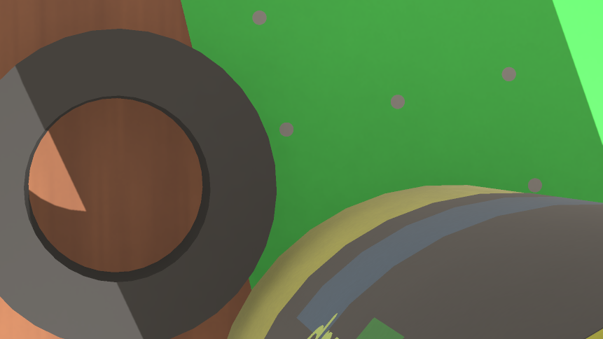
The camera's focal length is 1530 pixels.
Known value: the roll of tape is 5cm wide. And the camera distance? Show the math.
Physical size = 5.0 cm (from the question)
Endpoints: (4, 300), (229, 75)
Size in pixels = sqrt((229 - 4)**2 + (300 - 75)**2) = 318 px
Depth = focal length * physical size / size in pixels = 1530 * 5.0 / 318 = 24.1 cm
